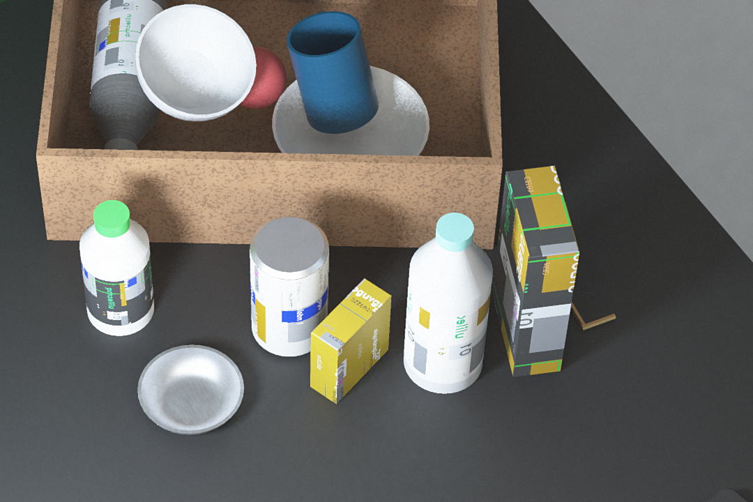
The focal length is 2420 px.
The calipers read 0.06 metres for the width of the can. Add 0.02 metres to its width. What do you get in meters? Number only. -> 0.08
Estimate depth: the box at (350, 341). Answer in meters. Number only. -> 1.87
